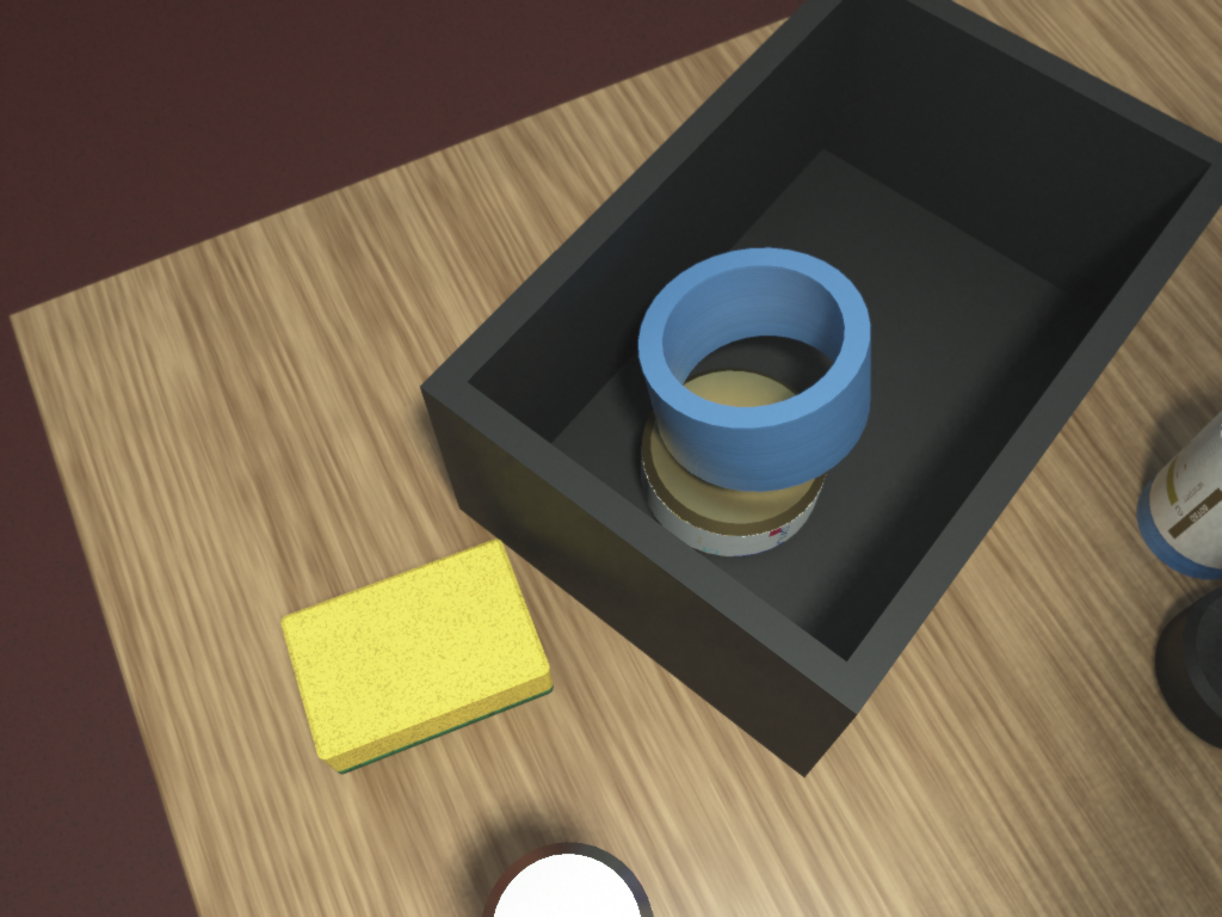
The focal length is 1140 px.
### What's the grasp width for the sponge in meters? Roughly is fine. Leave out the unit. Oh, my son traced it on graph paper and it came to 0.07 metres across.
0.07

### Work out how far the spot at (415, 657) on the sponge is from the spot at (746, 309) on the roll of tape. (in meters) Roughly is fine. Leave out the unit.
0.21

